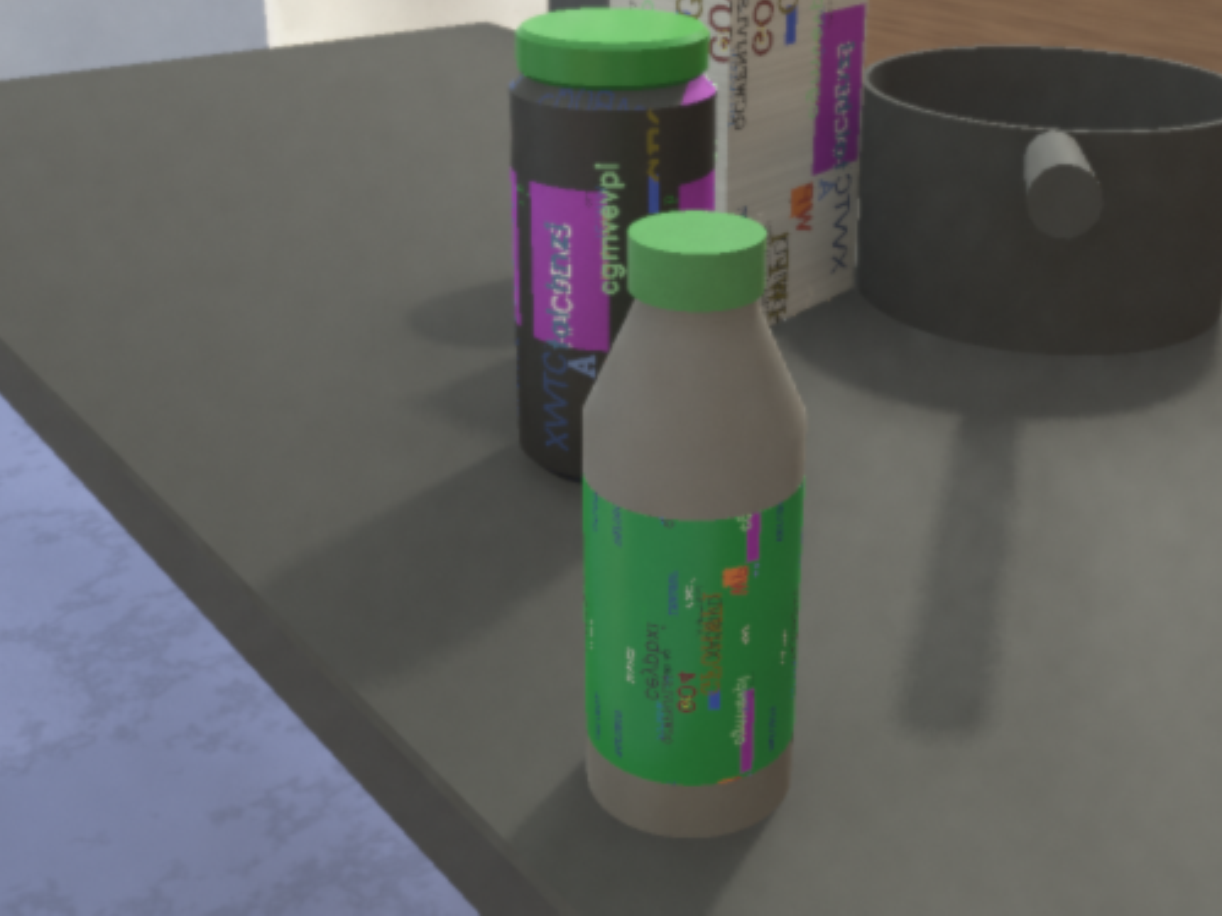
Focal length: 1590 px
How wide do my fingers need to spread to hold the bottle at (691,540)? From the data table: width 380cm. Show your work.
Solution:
380cm can't be right, so I'll go by the picture.
Depth ≈ 35.7 cm
Edges: (584, 524), (802, 524)
Apparent span = 802 − 584 = 218 px
Actual span = depth × apparent span ÷ focal length = 35.7 × 218 ÷ 1590 = 4.9 cm
